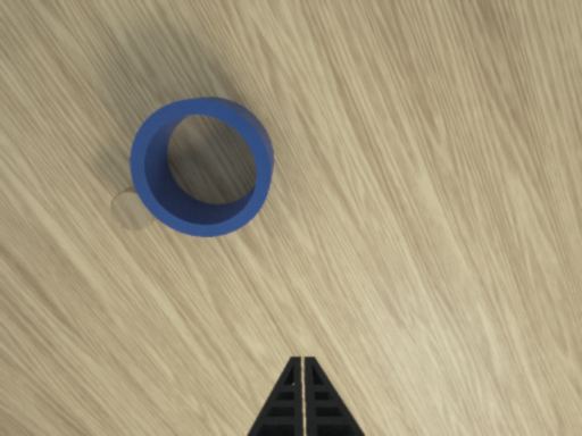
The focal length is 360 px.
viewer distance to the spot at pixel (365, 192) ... 0.3 m.
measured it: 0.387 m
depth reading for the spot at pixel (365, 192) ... 0.387 m.
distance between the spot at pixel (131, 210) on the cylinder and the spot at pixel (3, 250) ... 0.186 m.
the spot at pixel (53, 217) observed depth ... 0.398 m.
